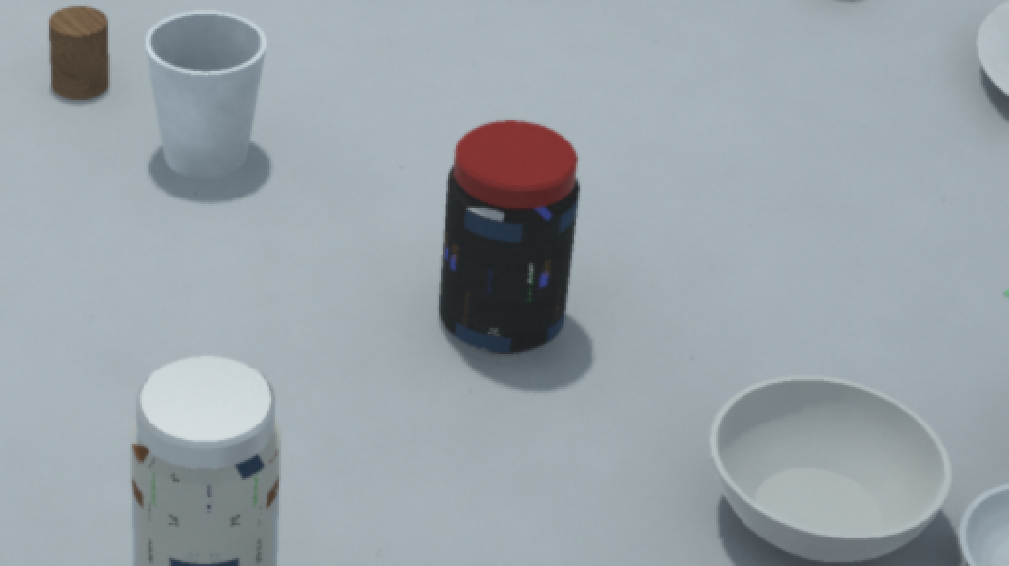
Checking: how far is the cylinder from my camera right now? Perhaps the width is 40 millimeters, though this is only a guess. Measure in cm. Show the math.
True size: about 3.3 cm
Edges: (52, 54), (107, 52)
Size in the image = sqrt((107 - 52)^2 + (54 - 52)^2) = 55 px
Focal length: about 2220 px
Depth = focal length * true size / size in the image = 2220 * 3.3 / 55 = 133.2 cm
